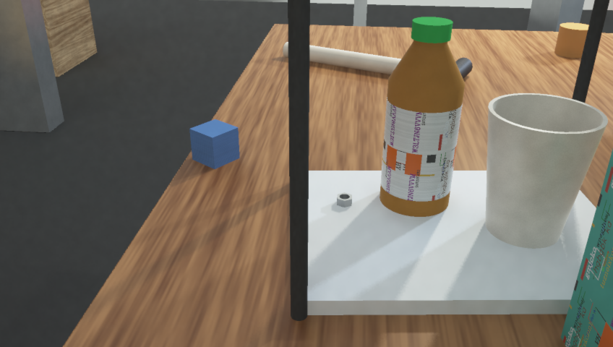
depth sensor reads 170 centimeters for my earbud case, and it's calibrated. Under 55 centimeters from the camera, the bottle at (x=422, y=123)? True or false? true
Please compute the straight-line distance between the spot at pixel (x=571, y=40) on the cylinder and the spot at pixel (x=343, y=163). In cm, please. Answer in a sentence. The segment joining the spot at pixel (x=571, y=40) on the cylinder and the spot at pixel (x=343, y=163) has a length of 57.1 centimeters.
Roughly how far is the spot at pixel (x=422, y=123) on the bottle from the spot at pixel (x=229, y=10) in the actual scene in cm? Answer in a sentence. Measured in 3D, the distance from the spot at pixel (x=422, y=123) on the bottle to the spot at pixel (x=229, y=10) is 444.7 centimeters.
